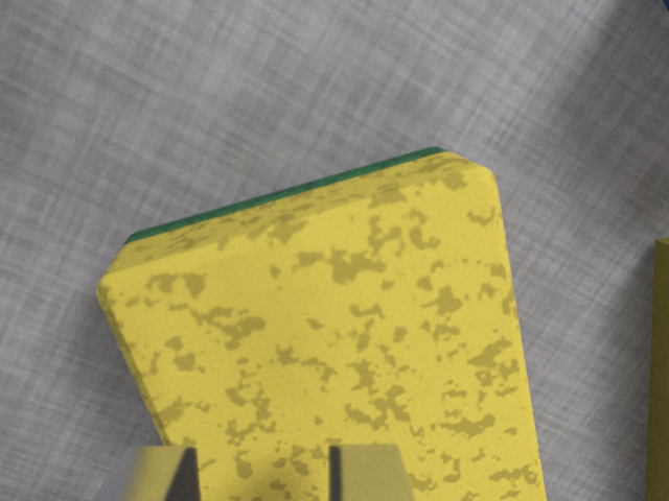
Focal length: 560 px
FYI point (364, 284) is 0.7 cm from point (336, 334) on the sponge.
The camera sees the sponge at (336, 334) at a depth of 6.6 cm.
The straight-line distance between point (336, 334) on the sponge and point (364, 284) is 0.7 cm.
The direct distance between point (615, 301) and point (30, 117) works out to 9.1 cm.
